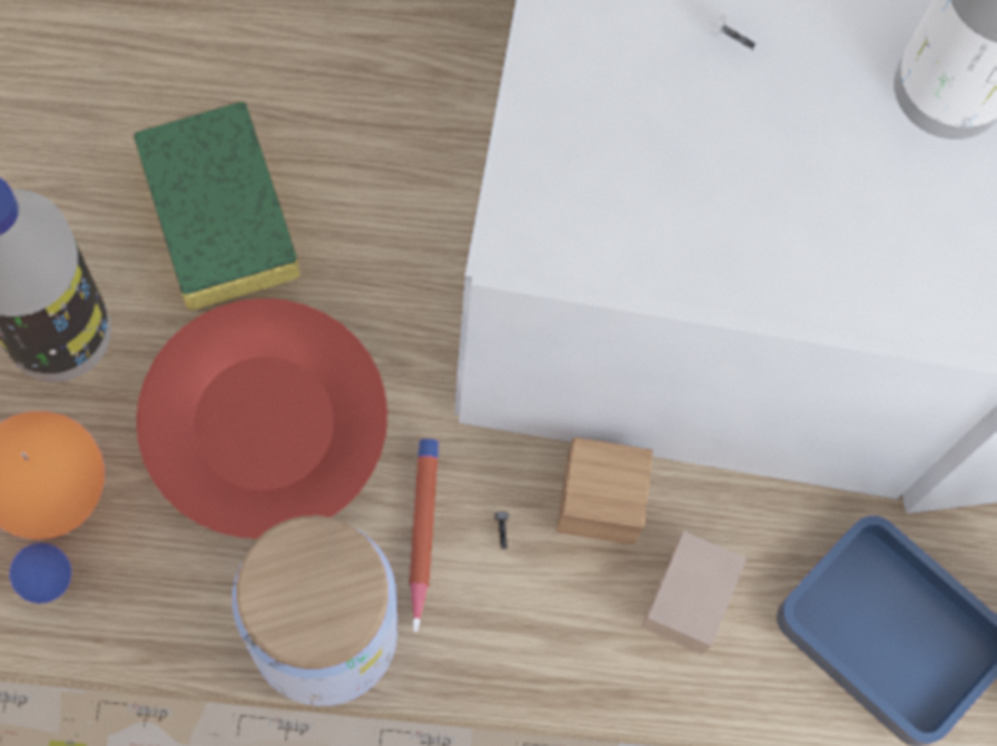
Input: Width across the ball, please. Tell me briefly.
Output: The span of the ball from edge to edge is 33 millimeters.
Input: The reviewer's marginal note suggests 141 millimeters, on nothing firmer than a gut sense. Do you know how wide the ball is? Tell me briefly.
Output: The width across the ball works out to 33 millimeters.
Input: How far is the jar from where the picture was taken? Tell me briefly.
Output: The range from the camera to the jar is 899 millimeters.
